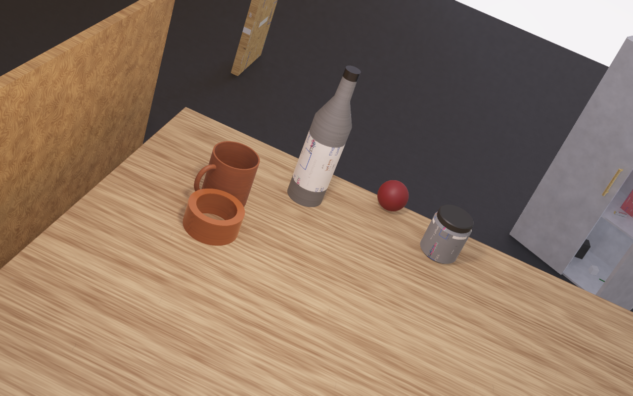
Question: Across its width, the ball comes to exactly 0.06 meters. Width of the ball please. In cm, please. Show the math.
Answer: Actual size = 6.0 cm (given)
Answer: 6.0 cm
